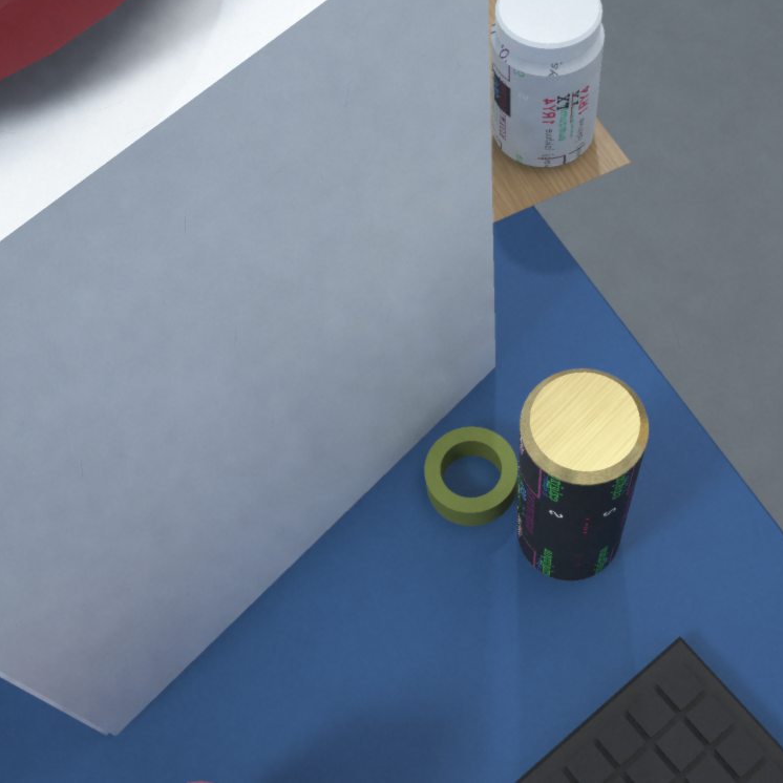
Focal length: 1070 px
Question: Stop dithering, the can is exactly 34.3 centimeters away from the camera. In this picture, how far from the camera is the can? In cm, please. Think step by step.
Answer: Depth = 34.3 cm (your figure)
No estimate is needed, so the answer is 34.3 cm.
